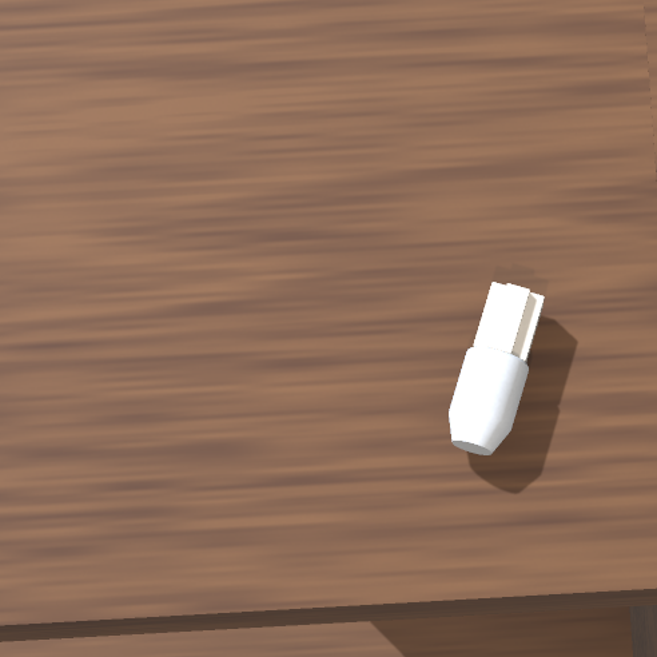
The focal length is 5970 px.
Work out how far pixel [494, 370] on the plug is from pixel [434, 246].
0.04 m.
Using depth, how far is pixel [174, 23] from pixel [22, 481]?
0.11 m.
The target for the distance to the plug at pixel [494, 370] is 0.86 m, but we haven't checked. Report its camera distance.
1.27 m.
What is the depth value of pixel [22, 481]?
1.27 m.
